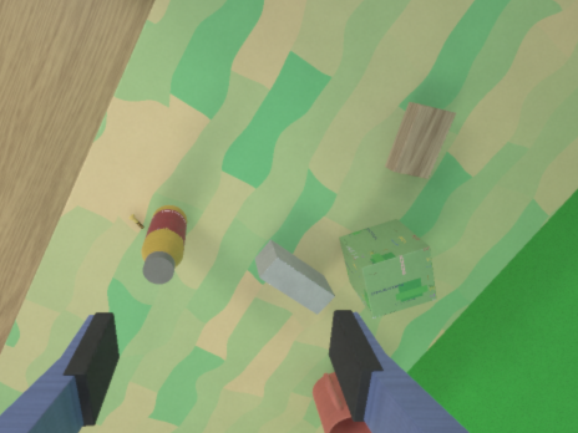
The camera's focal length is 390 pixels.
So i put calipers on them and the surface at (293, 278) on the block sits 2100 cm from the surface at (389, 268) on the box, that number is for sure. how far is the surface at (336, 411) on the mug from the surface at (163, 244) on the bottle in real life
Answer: 36 cm
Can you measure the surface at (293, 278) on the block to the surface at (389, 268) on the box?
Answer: I think there's been a mix-up: it looks like 11 cm, not 2100 cm.
